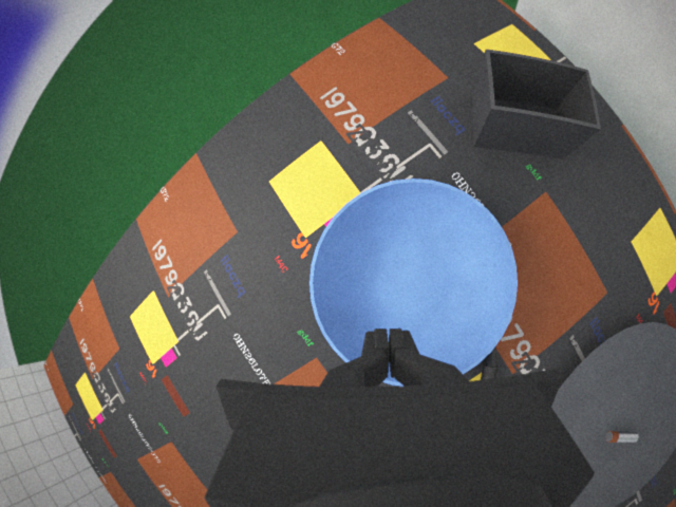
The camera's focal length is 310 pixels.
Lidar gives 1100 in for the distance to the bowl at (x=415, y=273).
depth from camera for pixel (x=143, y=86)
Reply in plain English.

Close to 66.9 in.

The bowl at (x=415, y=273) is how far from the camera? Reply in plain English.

Roughly 11.2 in. The 1100 in figure must have the wrong number or unit.

